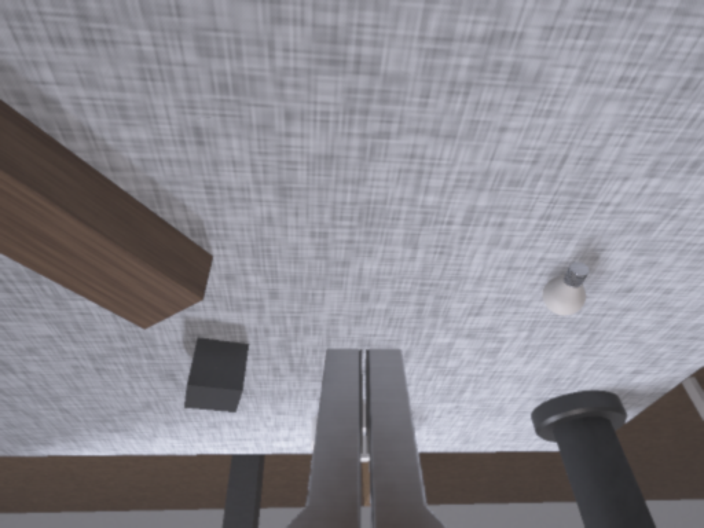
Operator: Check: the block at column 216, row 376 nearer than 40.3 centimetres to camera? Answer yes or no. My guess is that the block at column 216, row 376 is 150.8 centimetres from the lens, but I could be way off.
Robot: yes
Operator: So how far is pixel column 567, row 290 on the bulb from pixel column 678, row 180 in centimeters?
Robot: 8.5 centimetres
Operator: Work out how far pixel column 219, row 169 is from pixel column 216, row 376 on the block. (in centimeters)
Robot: 16.6 centimetres
